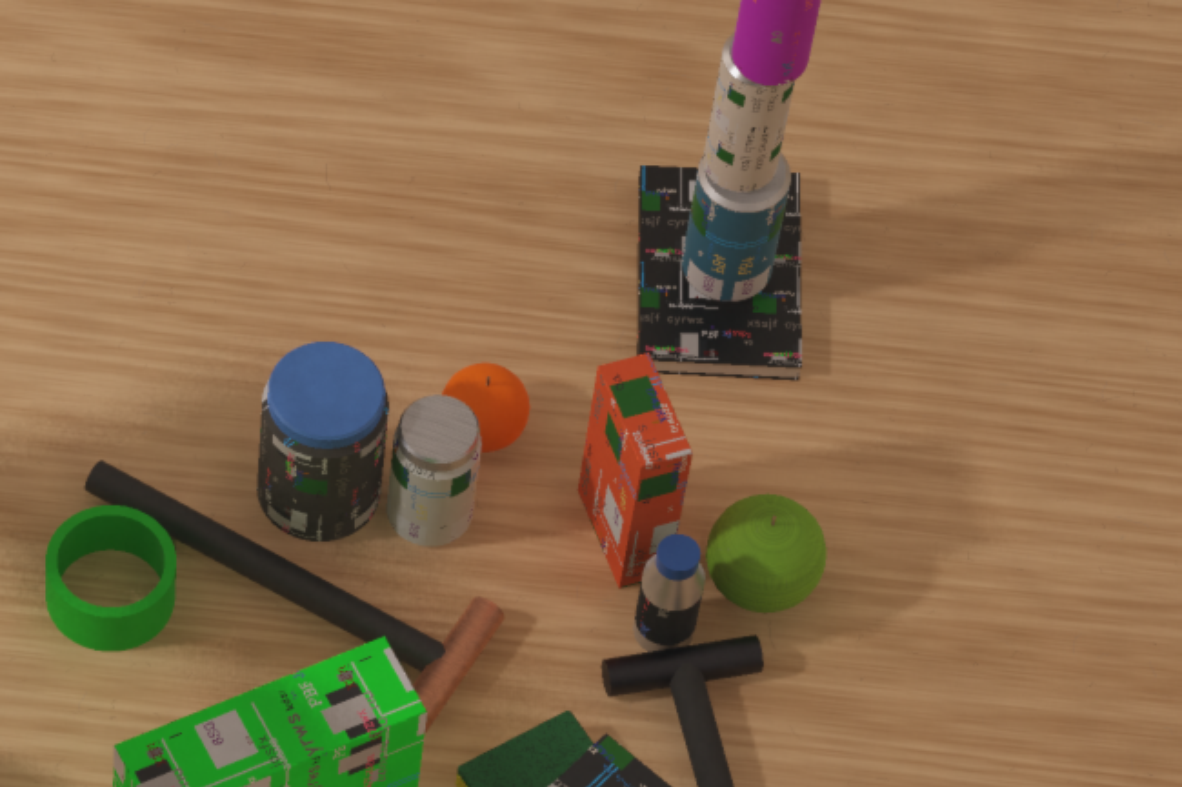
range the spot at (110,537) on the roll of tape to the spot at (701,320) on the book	47 centimetres
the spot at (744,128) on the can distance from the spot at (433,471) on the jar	32 centimetres
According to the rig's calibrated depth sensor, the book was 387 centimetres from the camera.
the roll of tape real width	9 centimetres
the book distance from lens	387 centimetres
